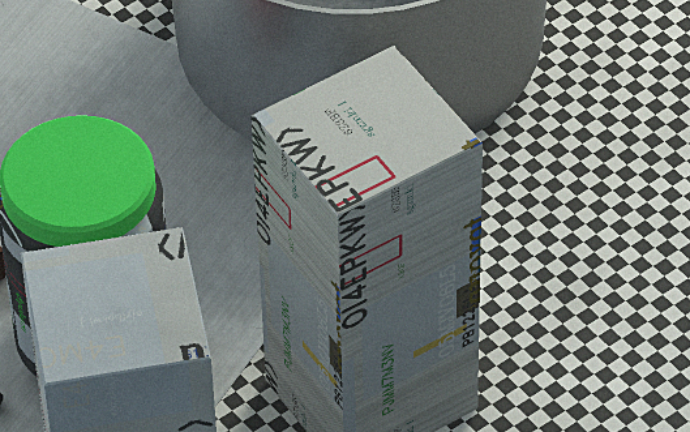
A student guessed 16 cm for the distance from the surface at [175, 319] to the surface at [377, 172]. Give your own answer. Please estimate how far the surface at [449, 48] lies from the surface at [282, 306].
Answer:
18 cm
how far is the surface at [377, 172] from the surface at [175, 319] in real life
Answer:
13 cm
